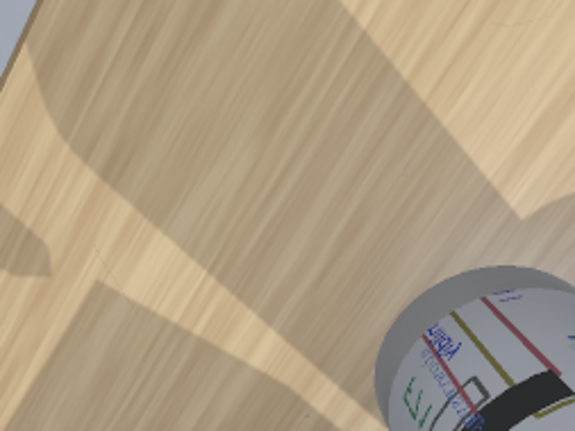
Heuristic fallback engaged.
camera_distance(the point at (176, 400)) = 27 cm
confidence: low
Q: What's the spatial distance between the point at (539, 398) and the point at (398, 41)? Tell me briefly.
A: Just about 8.4 cm.
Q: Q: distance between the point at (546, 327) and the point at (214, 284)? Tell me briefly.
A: Close to 7.8 cm.
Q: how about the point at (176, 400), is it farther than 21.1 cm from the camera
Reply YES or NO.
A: NO.
